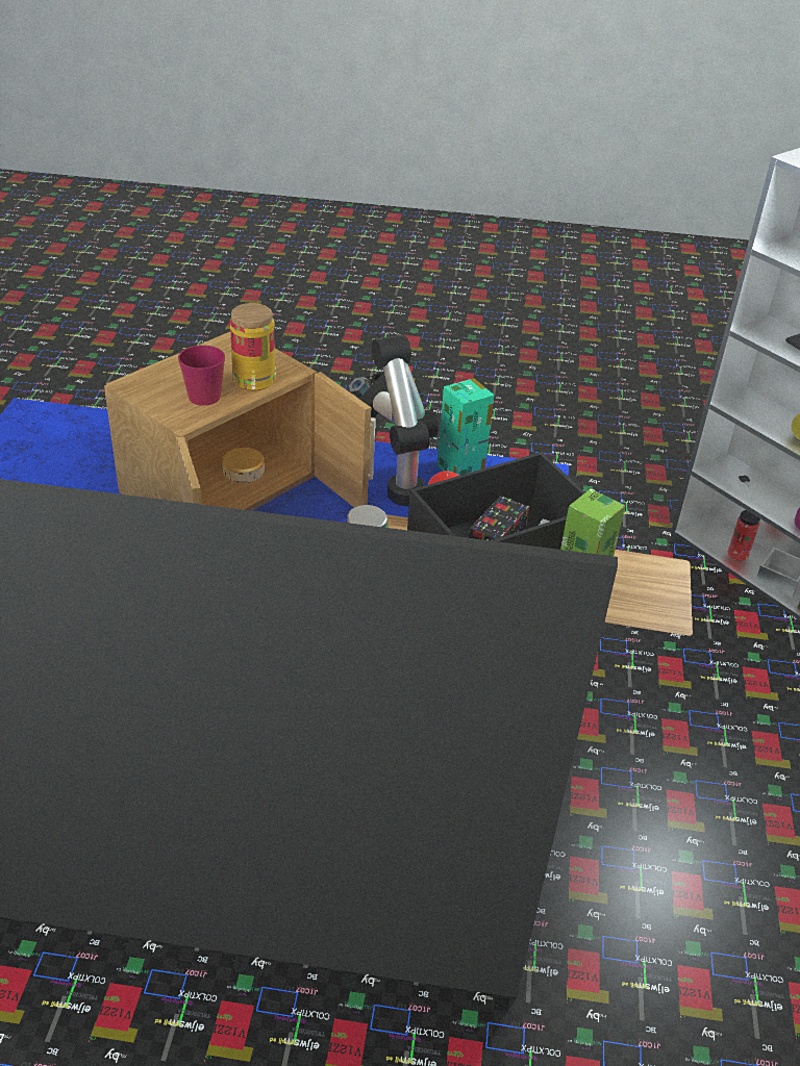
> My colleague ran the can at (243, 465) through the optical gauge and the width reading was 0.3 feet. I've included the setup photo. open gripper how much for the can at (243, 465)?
0.3 feet wide.
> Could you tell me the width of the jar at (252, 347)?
0.3 feet wide.
